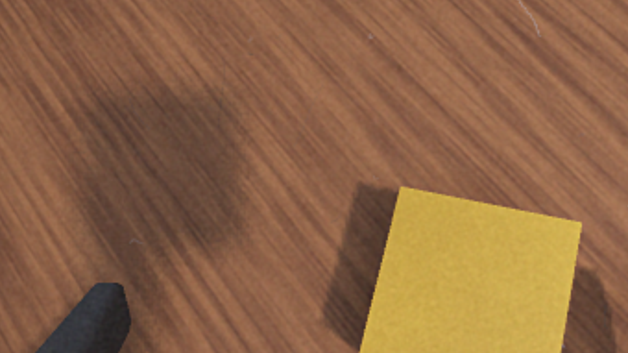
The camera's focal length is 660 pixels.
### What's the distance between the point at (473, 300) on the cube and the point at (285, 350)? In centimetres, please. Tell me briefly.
Estimated: 5.5 cm.

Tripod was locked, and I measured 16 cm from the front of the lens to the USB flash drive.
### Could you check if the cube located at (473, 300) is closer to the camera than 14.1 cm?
yes

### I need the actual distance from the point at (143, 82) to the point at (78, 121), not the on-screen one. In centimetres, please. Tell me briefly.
Somewhere around 2 cm.

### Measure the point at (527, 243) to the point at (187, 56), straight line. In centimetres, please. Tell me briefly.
approx 11 cm

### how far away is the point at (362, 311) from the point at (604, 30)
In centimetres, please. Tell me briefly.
Estimated: 9 cm.

